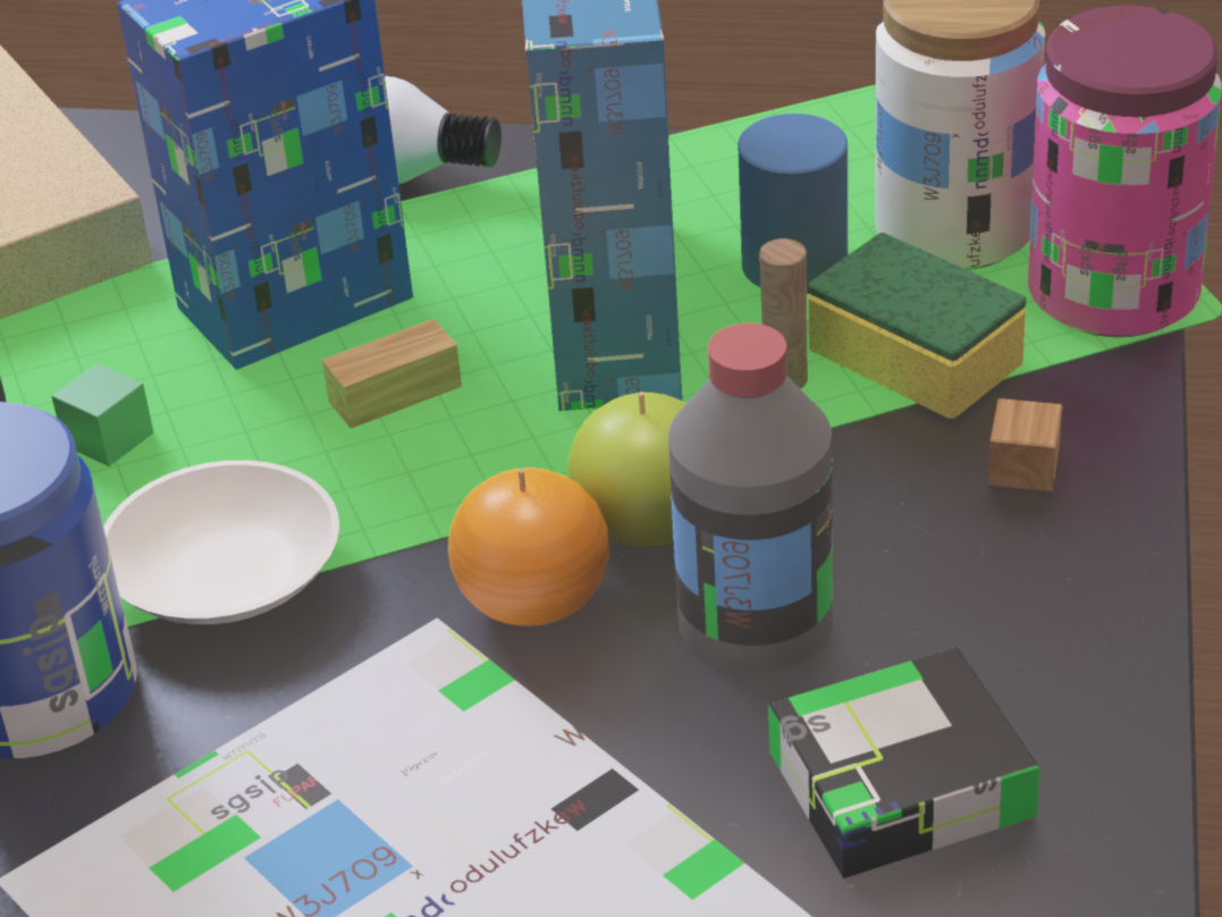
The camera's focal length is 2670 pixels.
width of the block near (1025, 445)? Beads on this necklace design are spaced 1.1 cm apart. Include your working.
Depth ≈ 115.0 cm
Edge pixels: (990, 441), (1059, 448)
Size in the image = √((1059 − 990)² + (448 − 441)²) = 69 px
Physical size = depth × size in the image / focal length = 115.0 × 69 / 2670 = 3.0 cm
